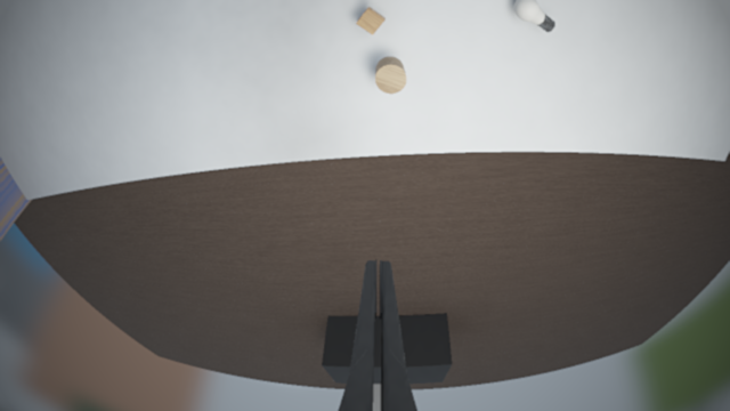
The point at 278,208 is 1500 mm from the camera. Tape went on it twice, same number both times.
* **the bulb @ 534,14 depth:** 244 mm
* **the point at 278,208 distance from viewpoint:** 1500 mm
